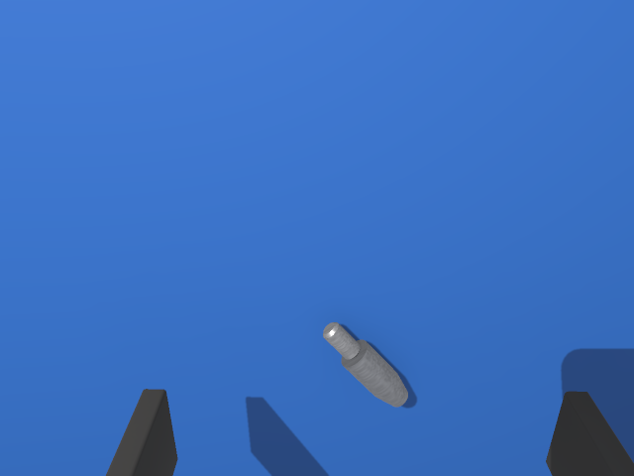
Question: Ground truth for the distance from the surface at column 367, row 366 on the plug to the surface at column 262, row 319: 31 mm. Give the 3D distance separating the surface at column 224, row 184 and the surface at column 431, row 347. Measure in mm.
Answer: 73 mm

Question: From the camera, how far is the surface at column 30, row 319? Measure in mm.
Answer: 143 mm

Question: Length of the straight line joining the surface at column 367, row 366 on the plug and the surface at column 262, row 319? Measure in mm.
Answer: 31 mm

